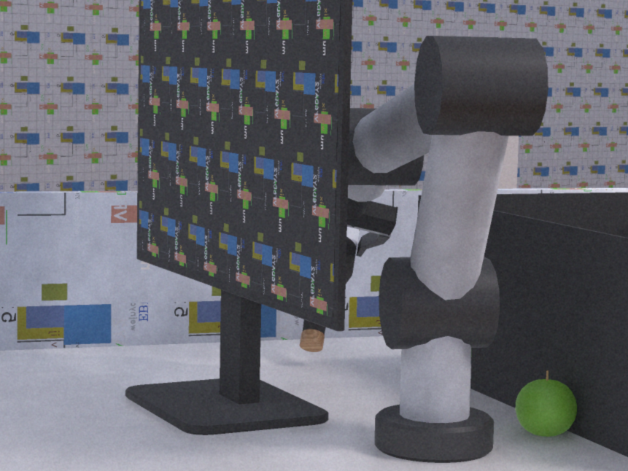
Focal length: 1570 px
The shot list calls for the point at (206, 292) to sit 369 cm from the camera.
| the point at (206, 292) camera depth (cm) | 215 |
